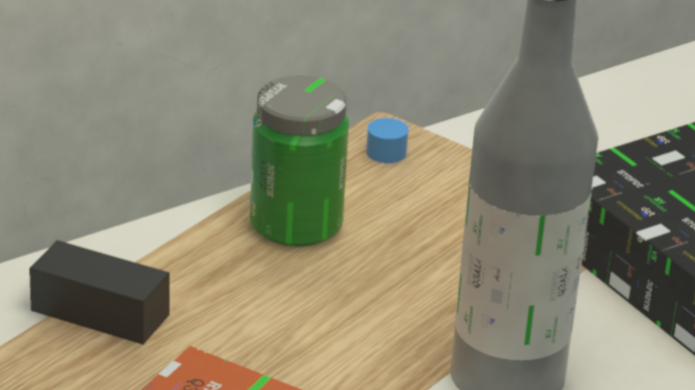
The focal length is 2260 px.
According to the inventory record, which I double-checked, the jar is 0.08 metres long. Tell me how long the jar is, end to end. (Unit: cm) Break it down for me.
True size ~ 8.0 cm, as given
So the length is 8.0 cm.
